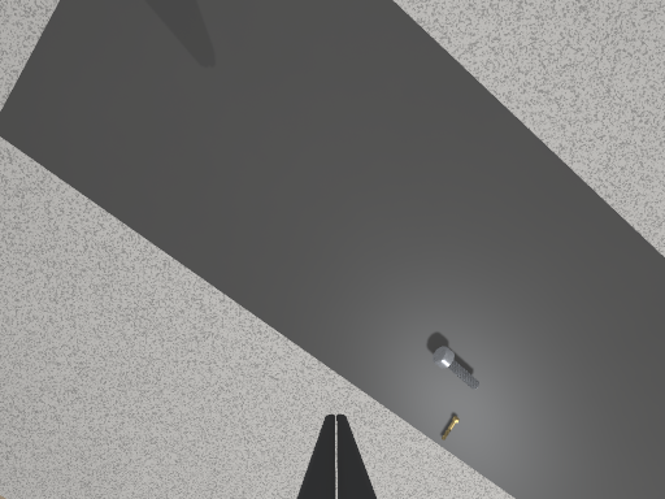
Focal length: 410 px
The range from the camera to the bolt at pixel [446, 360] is 11.9 in.
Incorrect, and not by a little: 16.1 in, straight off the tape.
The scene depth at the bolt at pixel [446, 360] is 16.1 in.
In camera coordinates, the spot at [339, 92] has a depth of 14 in.
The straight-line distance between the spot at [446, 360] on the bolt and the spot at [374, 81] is 10.8 in.
